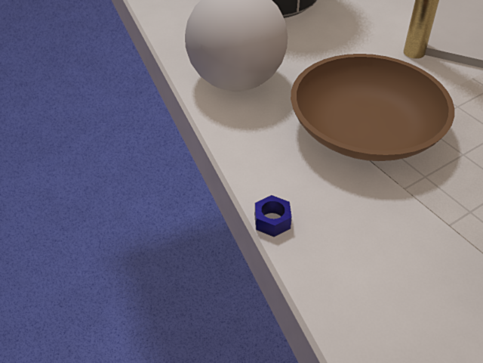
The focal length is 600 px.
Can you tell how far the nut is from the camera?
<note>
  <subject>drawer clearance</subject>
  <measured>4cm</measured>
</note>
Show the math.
Physical span ≈ 1.7 cm
Edges: (254, 216), (291, 216)
Apparent span = 291 - 254 = 37 px
Distance = focal length · physical span / apparent span = 600 · 1.7 / 37 = 27.6 cm
